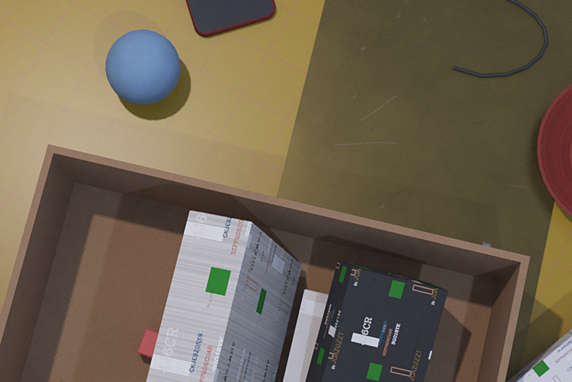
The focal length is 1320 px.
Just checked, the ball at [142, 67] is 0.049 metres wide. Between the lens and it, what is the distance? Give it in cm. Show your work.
Physical size = 4.9 cm (your figure)
Endpoints: (105, 66), (180, 66)
Size in the image = 180 - 105 = 75 px
Distance = focal length * physical size / size in the image = 1320 * 4.9 / 75 = 86.2 cm
